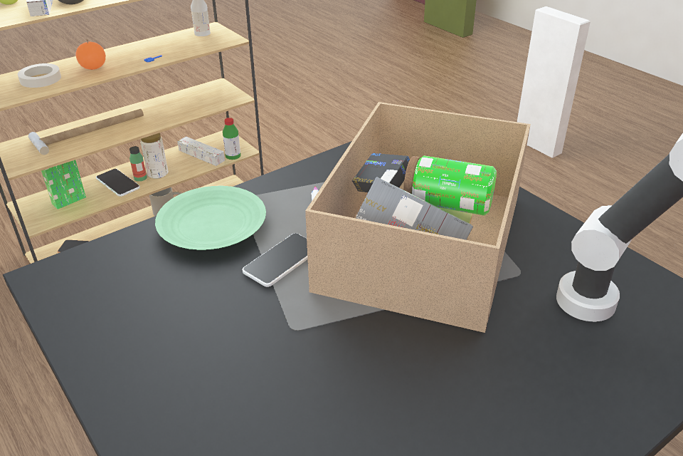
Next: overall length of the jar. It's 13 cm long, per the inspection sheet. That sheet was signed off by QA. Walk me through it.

True span = 13.0 cm (as stated)
No estimate is needed, so the answer is 13.0 cm.
